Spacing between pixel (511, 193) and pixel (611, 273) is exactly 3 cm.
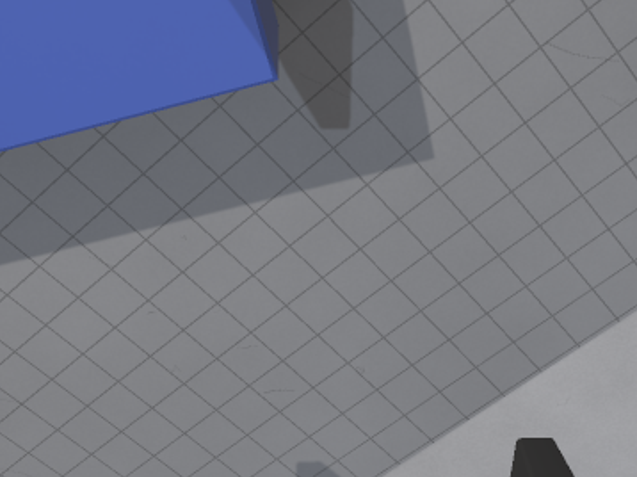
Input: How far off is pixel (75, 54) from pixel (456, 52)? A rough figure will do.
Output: around 7 cm
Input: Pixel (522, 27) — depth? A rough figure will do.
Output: around 16 cm
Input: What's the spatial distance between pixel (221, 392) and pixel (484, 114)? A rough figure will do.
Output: around 8 cm
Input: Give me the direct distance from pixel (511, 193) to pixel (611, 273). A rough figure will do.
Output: 3 cm
